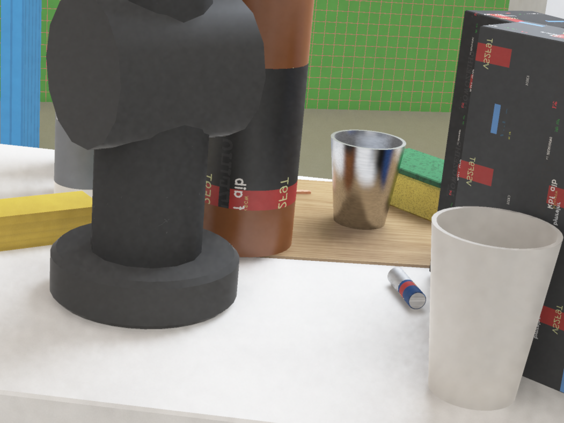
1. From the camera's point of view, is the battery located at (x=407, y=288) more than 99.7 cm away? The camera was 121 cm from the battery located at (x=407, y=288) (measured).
yep
